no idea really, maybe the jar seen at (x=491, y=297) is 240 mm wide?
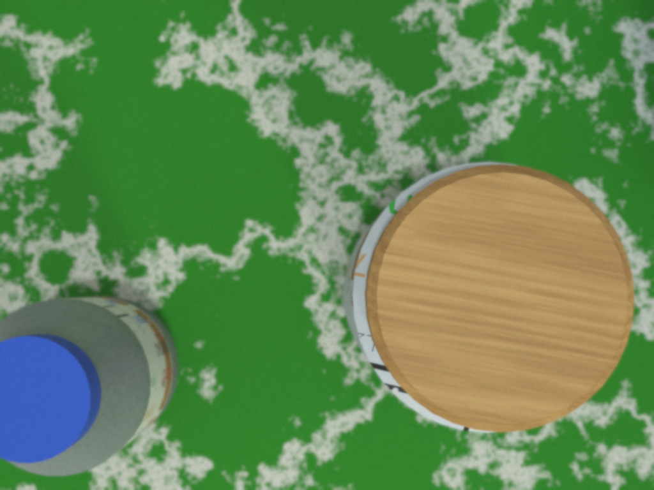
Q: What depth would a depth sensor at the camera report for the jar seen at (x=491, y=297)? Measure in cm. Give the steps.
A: Physical span ≈ 6.2 cm
Opposite edges: (394, 199), (591, 395)
Span in pixels = √((591 - 394)² + (395 - 199)²) = 278 px
Focal length ≈ 1120 px
Distance from the camera = focal length × physical span / span in pixels = 1120 × 6.2 / 278 = 25.0 cm
